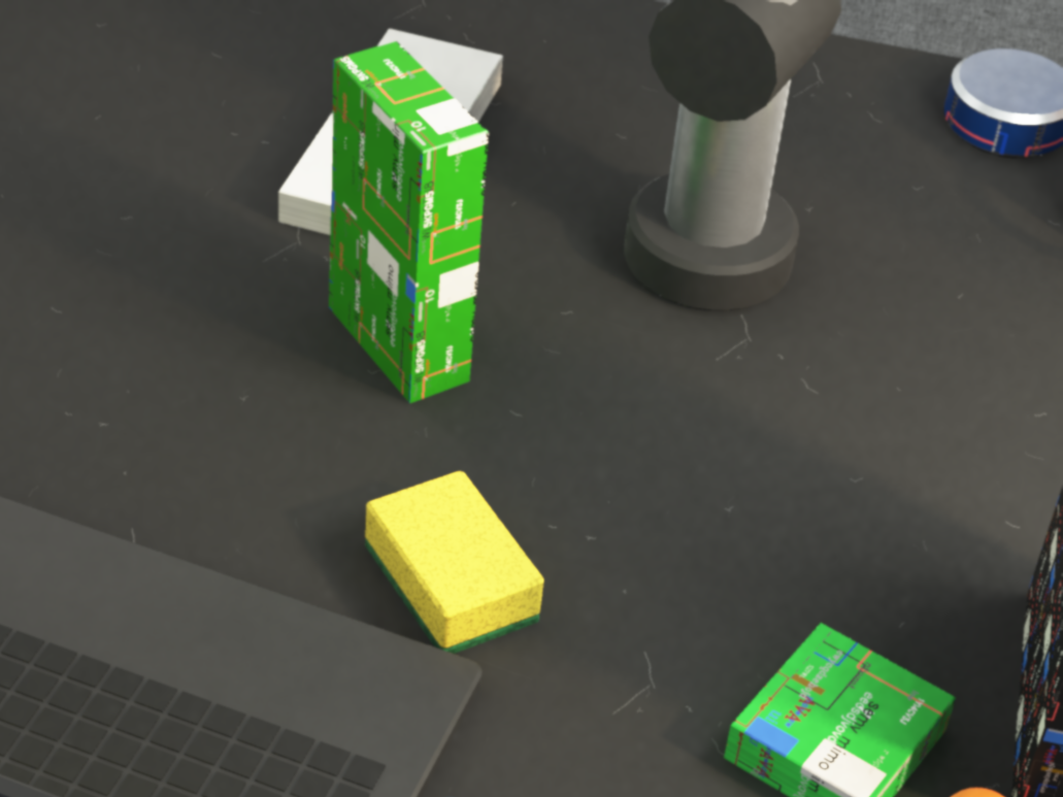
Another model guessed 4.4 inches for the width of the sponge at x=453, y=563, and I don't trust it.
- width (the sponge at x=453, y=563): 2.6 inches.
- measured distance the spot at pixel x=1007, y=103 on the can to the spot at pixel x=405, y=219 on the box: 19.1 inches.
